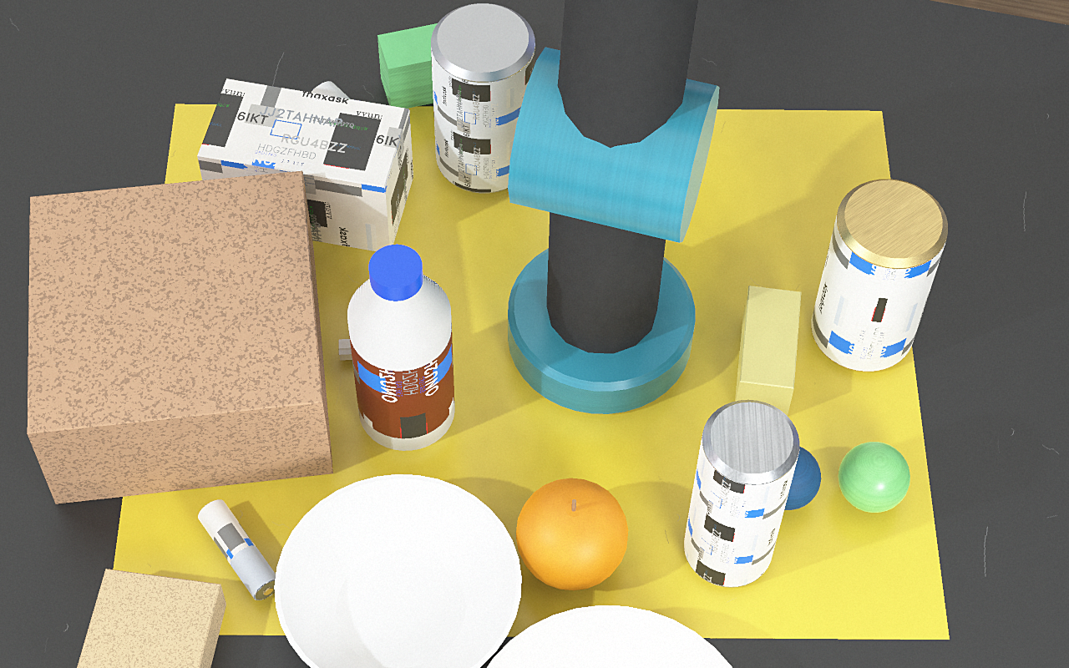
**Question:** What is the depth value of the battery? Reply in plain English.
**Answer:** The battery sits 44.5 inches from the camera.

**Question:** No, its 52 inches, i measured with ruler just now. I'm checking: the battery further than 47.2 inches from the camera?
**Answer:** yep

